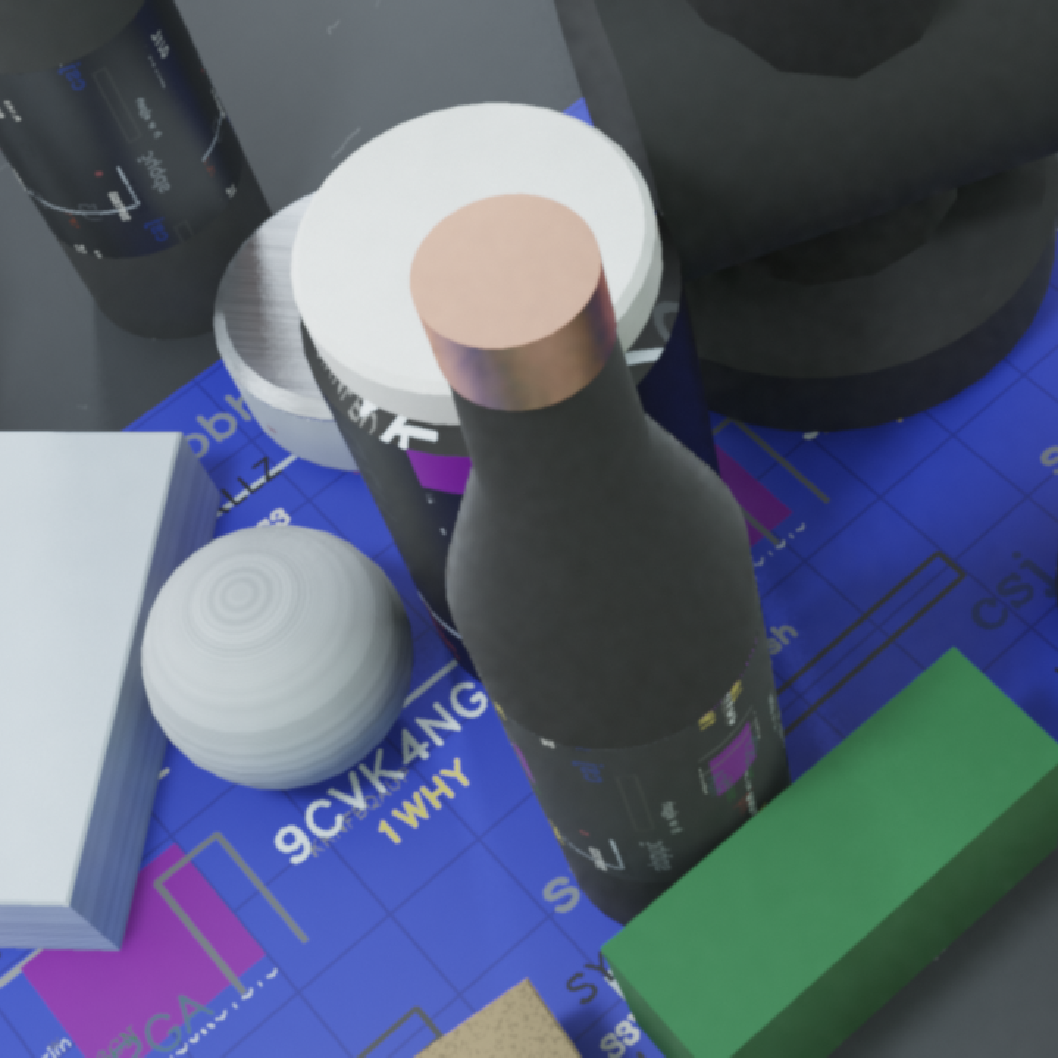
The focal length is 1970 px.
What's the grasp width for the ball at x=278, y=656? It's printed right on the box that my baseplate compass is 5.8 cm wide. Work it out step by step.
Distance from the camera ≈ 48.4 cm
Edge pixels: (143, 656), (413, 656)
Size in the image = 413 - 143 = 270 px
Actual size = distance from the camera * size in the image / focal length = 48.4 * 270 / 1970 = 6.6 cm
